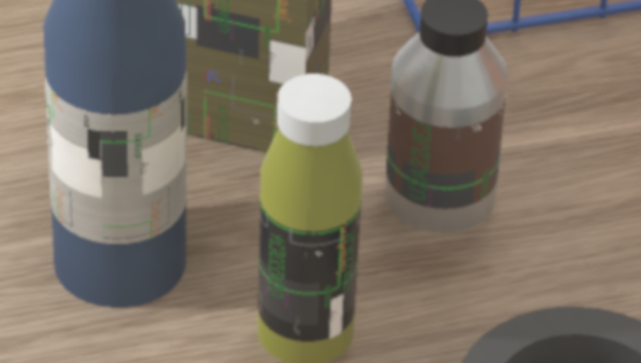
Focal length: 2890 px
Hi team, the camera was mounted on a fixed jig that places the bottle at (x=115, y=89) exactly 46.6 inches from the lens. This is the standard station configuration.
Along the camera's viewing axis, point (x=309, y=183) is 46.4 inches out.
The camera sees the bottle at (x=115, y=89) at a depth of 46.6 inches.
